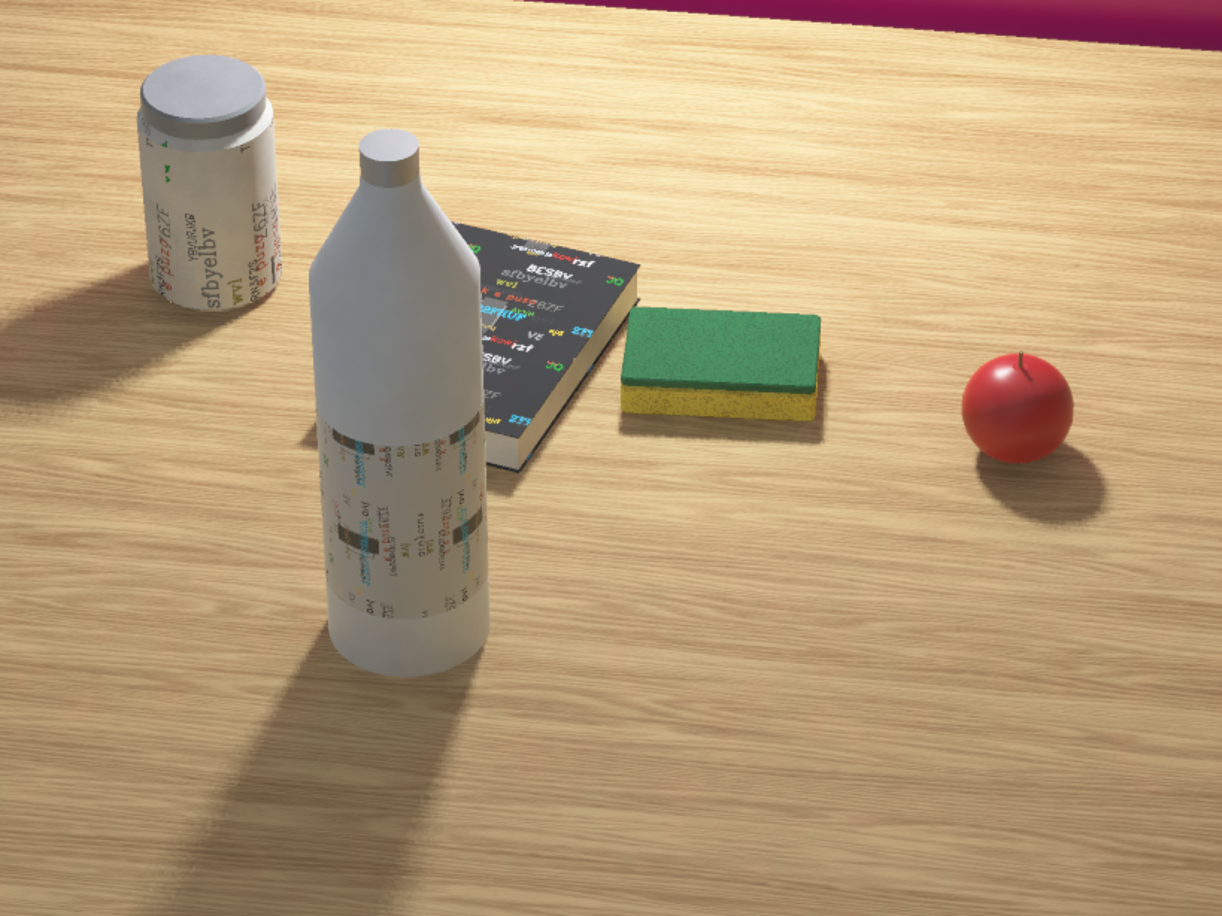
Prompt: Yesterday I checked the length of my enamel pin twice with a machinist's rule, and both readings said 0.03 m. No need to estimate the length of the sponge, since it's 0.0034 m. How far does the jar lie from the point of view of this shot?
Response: 2.5 m, roughly.

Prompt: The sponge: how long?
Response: About 0.11 m, going by the photo. Is 0.0034 m a typo?

